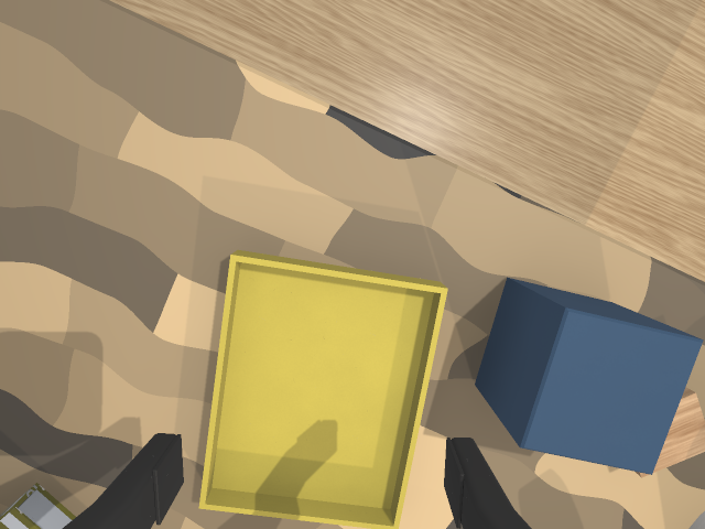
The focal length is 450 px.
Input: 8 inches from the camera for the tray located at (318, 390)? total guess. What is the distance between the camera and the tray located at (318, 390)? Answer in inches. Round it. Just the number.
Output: 9
